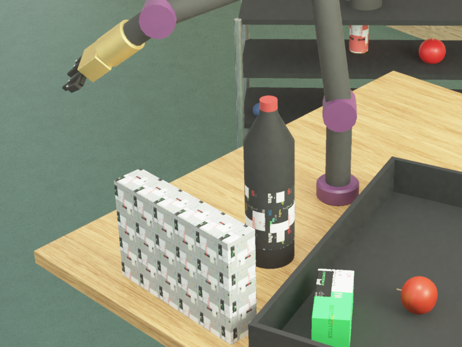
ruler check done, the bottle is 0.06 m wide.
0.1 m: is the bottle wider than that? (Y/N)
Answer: N
